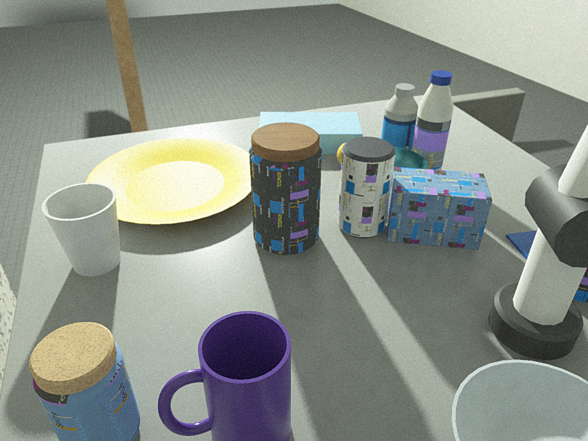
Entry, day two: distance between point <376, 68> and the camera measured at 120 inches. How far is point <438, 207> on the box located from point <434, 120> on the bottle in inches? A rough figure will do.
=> Straight line: 7 inches.
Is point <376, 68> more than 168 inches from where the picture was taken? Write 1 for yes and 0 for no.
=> 0
